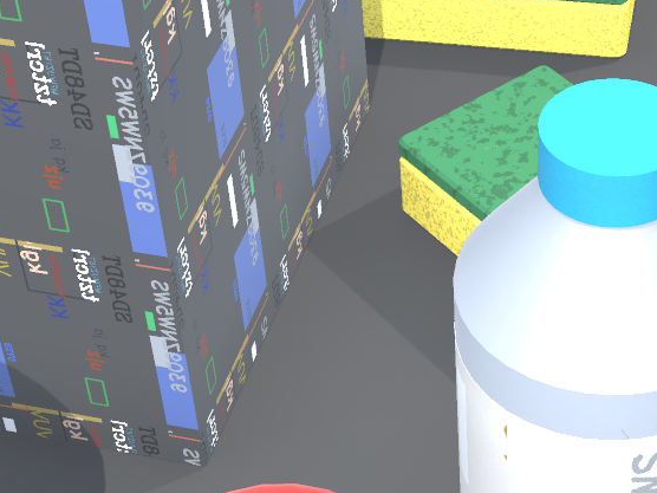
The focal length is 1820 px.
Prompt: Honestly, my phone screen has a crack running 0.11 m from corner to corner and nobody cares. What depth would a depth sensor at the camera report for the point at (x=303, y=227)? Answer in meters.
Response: That's 0.52 m.

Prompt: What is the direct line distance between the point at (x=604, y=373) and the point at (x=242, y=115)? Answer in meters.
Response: I get 0.14 m.

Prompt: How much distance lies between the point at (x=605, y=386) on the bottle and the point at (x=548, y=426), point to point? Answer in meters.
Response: About 0.02 m apart.

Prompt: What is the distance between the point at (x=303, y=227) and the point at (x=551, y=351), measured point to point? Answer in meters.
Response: Looks like 0.18 m.

